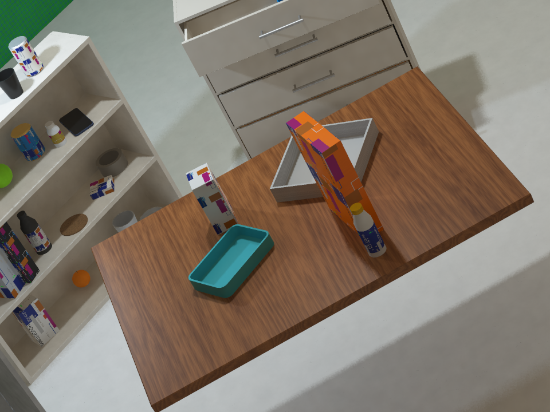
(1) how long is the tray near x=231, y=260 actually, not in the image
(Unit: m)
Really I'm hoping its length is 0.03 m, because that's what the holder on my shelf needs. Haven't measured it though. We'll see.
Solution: About 0.22 m
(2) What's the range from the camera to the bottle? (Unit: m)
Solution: About 3.71 m
